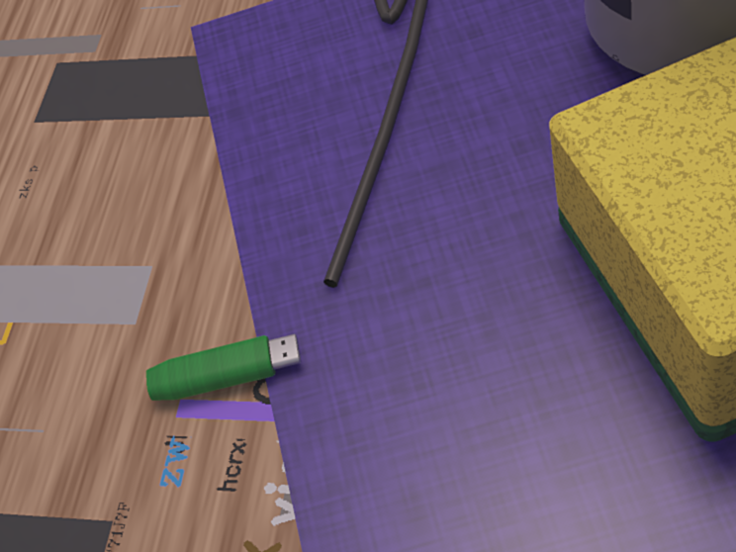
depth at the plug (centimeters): 29.2
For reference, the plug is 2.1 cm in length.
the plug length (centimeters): 2.1
